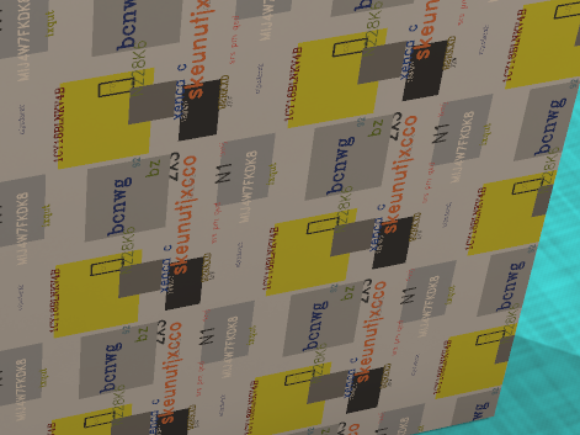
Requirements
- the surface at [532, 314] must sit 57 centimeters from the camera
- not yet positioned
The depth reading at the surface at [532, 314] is 66 centimeters.
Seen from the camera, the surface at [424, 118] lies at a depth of 52 centimeters.
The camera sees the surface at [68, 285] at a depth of 51 centimeters.
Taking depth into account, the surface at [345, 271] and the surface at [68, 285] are 8 centimeters apart.
